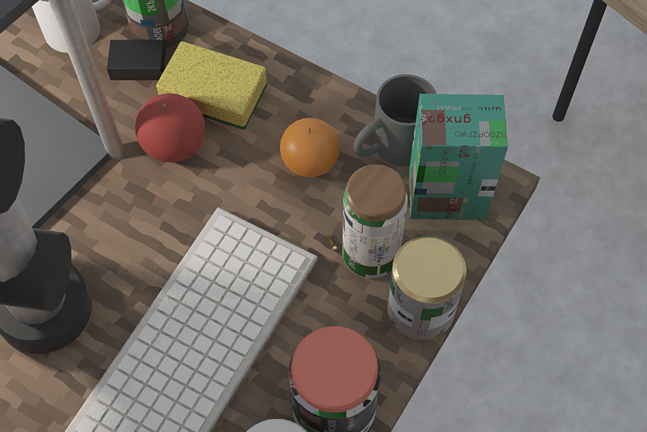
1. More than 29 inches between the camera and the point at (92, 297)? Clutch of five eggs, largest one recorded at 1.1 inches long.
yes
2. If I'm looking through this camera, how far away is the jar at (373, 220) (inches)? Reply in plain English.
38.3 inches, roughly.
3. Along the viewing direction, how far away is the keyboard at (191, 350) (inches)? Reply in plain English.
40.9 inches.
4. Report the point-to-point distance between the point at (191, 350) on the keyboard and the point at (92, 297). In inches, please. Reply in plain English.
Looks like 5.4 inches.
